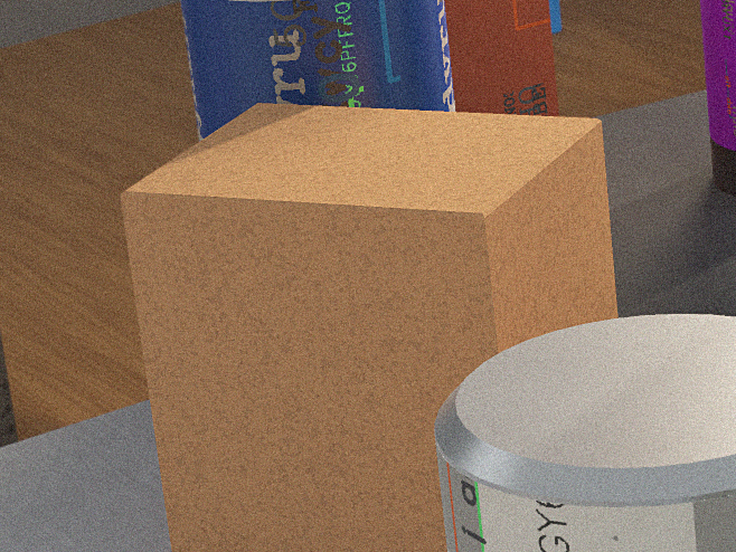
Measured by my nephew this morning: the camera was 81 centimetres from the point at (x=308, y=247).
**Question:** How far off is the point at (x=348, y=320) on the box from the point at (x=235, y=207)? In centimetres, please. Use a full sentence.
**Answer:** The vector from the point at (x=348, y=320) on the box to the point at (x=235, y=207) has a length of 4.2 centimetres.

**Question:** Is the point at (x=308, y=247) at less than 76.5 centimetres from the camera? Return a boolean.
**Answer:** false

